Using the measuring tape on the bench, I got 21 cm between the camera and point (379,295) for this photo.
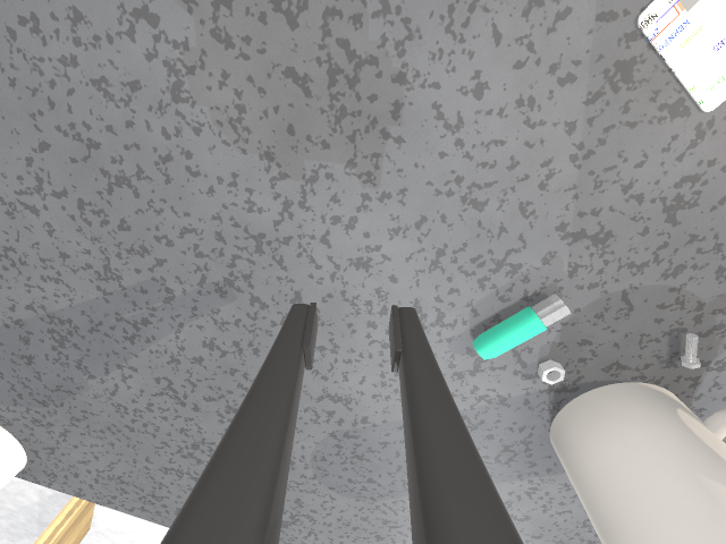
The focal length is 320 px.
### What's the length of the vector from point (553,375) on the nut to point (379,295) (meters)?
approximately 0.138 m

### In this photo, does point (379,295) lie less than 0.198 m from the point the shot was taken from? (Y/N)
N

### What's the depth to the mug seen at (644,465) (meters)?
approximately 0.182 m

